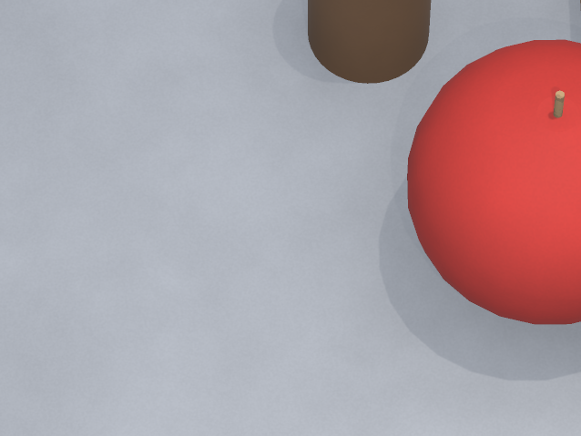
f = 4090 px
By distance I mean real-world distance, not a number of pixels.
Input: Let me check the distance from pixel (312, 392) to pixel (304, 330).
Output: 20 millimetres
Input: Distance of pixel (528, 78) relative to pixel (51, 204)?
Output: 153 millimetres
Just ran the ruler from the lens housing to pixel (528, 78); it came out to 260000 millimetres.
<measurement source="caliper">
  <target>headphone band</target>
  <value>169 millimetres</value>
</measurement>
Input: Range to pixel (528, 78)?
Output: Roughly 1126 millimetres. The 260000 millimetres figure must have the wrong number or unit.
